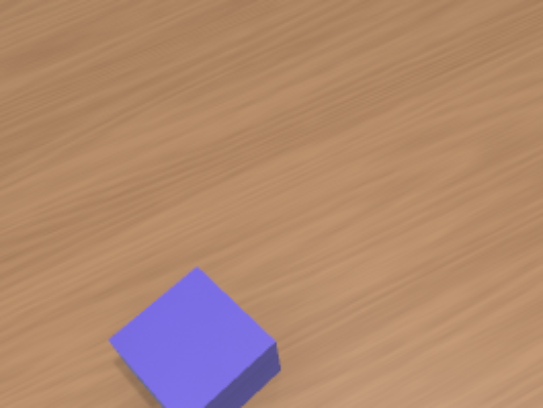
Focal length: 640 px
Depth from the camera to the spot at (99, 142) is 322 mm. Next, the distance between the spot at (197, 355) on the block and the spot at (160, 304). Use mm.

Roughly 26 mm.

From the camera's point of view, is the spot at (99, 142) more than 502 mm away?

No.

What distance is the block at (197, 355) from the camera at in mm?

Roughly 221 mm.

